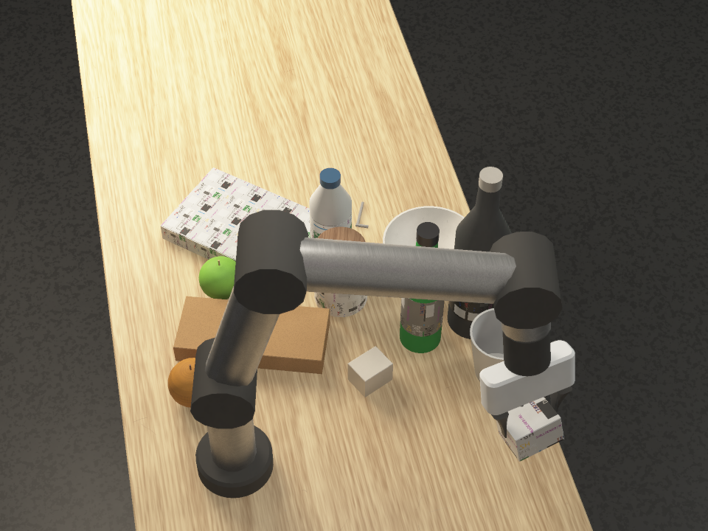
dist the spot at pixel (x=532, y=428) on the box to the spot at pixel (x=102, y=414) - 141 centimeters.
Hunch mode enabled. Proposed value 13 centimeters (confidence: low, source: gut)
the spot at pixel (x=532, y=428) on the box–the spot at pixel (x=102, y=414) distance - 141 centimeters.
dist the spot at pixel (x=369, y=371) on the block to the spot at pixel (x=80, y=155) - 174 centimeters.
